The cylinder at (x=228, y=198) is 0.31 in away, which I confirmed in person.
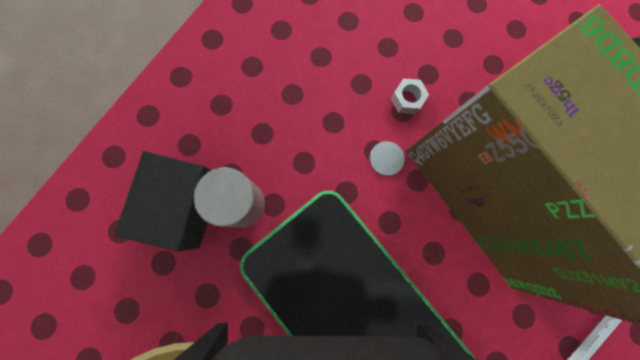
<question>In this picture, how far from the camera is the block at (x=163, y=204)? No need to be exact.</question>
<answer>7 in</answer>
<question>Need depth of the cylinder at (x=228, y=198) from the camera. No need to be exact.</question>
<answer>I think there's been a mix-up: it looks like 6 in, not 0.31 in.</answer>
